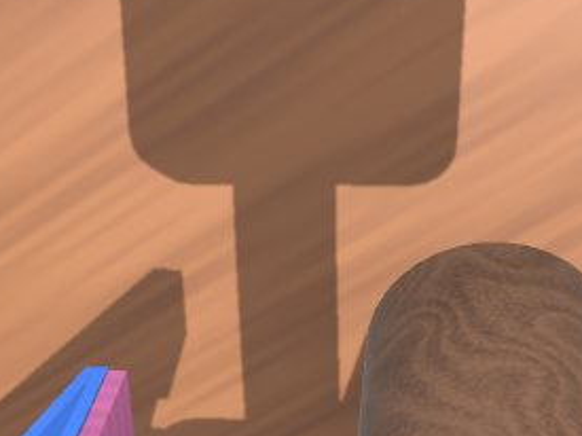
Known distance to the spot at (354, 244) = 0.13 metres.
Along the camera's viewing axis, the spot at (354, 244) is 0.13 metres out.
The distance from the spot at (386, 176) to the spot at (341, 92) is 0.014 metres.
